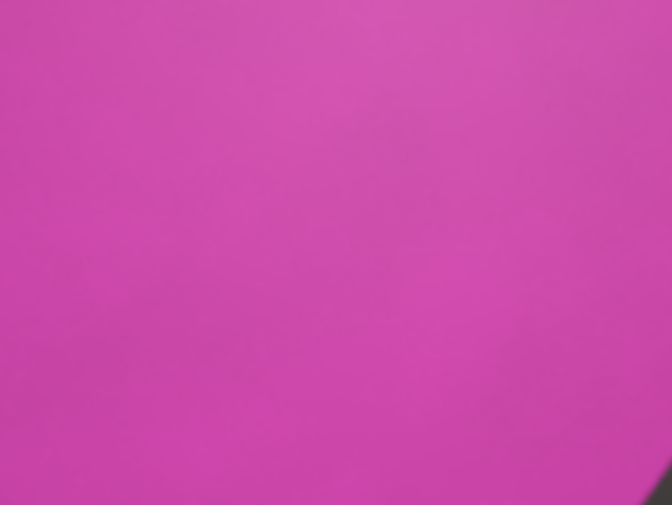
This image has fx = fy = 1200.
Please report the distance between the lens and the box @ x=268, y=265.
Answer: 15.8cm
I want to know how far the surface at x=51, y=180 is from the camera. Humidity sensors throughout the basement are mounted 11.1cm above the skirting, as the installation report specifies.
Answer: 15.9cm
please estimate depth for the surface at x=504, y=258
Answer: 15.8cm
